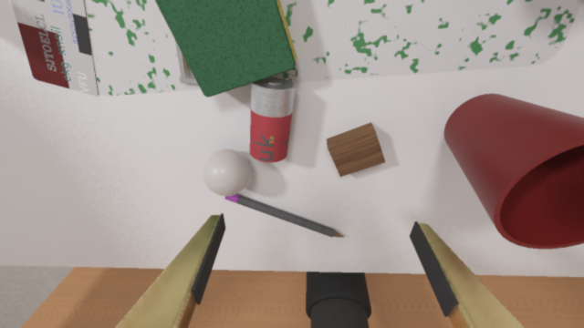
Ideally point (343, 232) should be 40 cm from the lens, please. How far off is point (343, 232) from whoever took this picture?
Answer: ~29.6 cm
